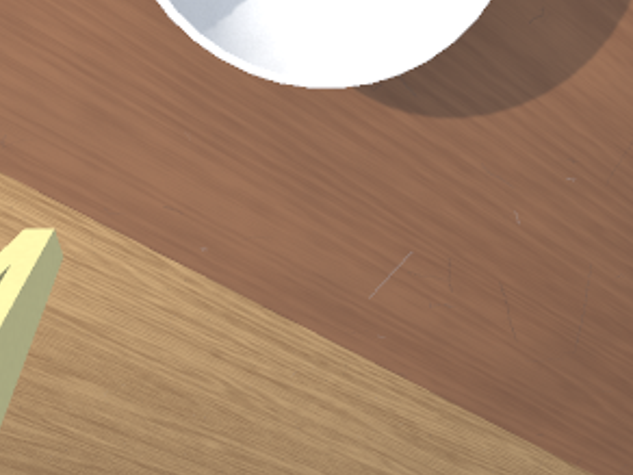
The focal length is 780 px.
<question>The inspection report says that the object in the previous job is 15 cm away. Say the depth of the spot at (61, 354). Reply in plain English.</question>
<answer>Its depth is about 171.4 cm.</answer>
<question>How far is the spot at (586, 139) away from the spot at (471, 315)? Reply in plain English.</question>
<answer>Roughly 9.6 cm.</answer>
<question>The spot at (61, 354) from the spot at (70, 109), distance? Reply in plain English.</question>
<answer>approx 153.2 cm</answer>
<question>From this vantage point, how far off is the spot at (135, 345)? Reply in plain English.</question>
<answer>I'd estimate 168.8 cm.</answer>
